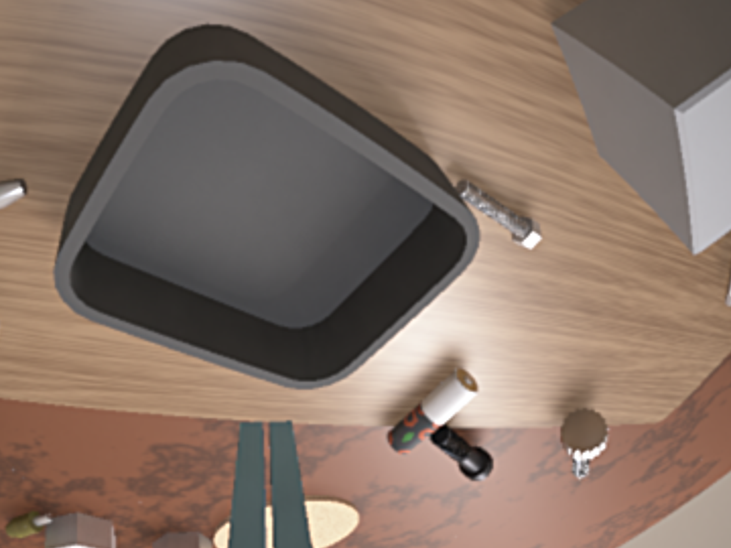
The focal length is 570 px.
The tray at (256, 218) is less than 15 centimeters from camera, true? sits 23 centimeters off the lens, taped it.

No.

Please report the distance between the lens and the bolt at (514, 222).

26.5 centimeters.

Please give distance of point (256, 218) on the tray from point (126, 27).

9.3 centimeters.

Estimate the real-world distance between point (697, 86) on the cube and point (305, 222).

16 centimeters.

